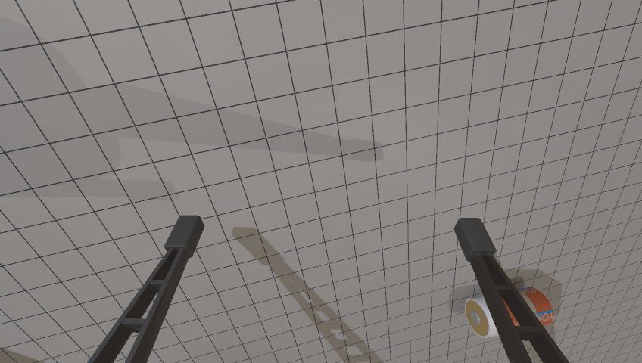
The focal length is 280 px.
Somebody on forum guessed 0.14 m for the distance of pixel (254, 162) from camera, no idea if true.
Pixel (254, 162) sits 0.133 m from the camera.
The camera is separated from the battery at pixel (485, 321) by 0.191 m.
